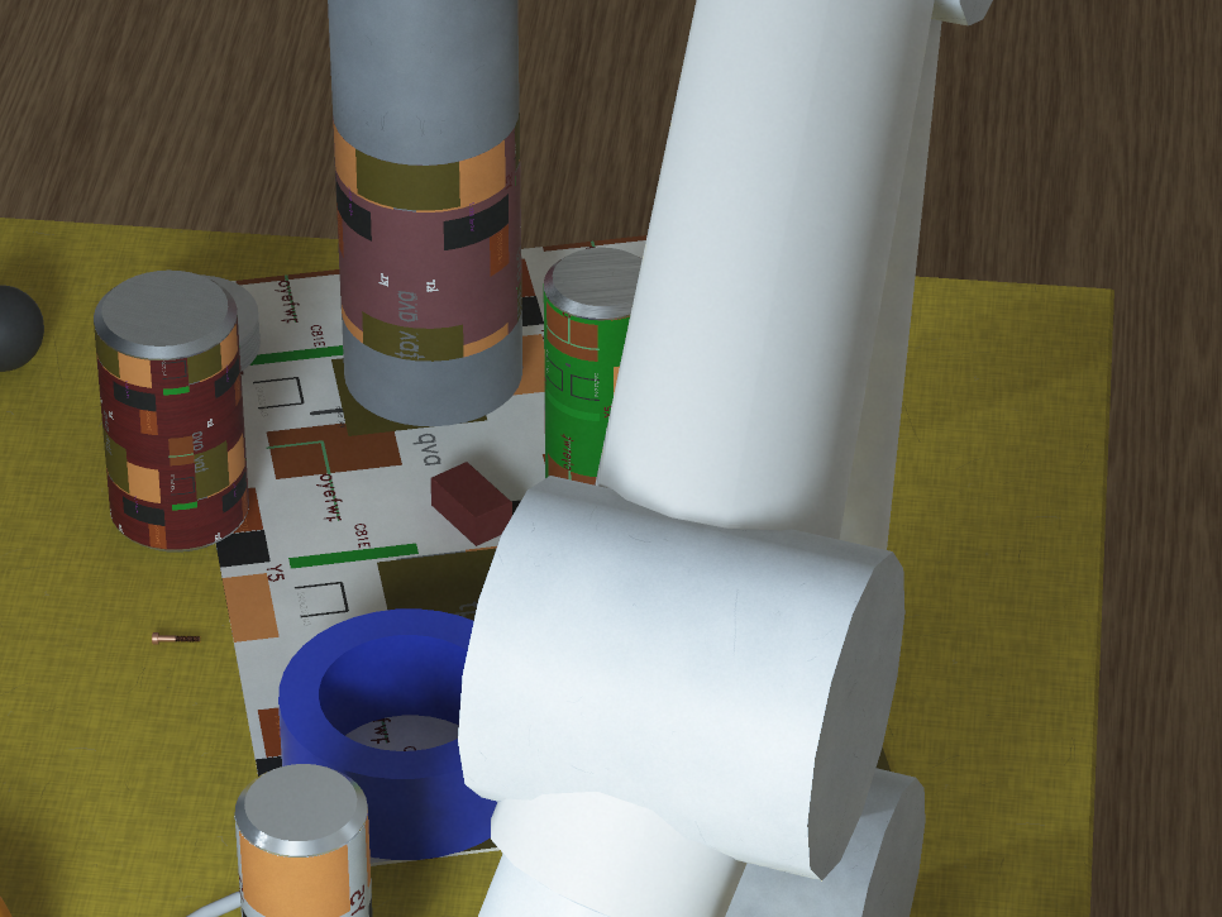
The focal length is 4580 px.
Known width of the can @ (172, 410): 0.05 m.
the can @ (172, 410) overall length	0.1 m
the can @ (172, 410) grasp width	0.05 m
